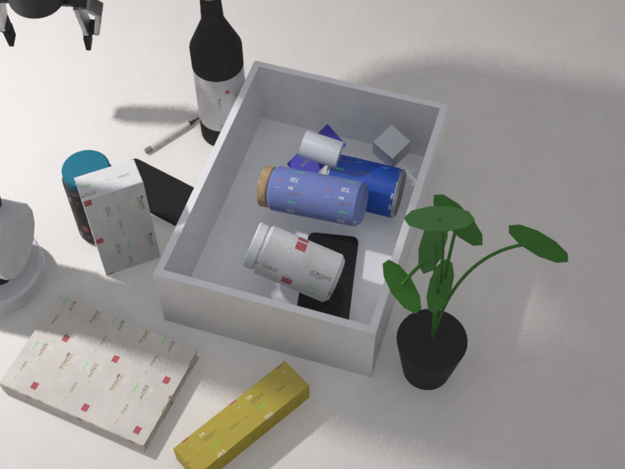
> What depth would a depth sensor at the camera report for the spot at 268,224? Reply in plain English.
Roughly 1514 millimeters from the viewpoint.
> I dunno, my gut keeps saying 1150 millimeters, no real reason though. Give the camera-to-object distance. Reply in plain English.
The camera is 1514 millimeters from the spot at 268,224.
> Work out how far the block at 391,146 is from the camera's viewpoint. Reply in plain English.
Looks like 1488 millimeters.
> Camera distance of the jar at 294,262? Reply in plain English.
Looks like 1368 millimeters.
